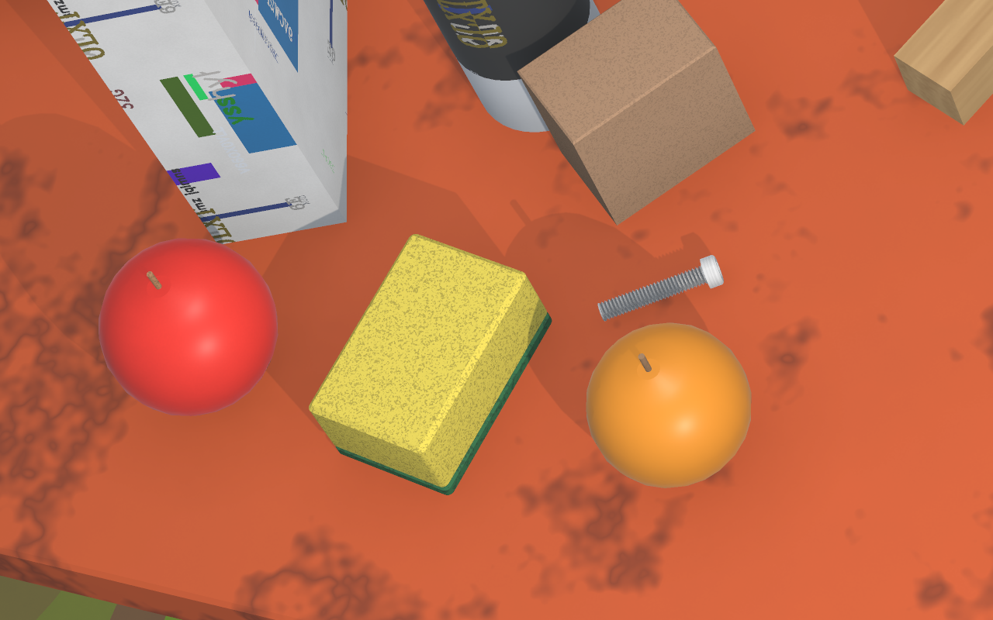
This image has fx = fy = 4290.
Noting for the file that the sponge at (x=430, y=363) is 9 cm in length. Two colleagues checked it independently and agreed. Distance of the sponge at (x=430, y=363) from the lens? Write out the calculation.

True size ≈ 9.0 cm (as stated)
Opposite edges: (371, 465), (490, 260)
Apparent size = sqrt((490 - 371)^2 + (465 - 260)^2) = 237 px
Depth = focal length * true size / apparent size = 4290 * 9.0 / 237 = 162.9 cm
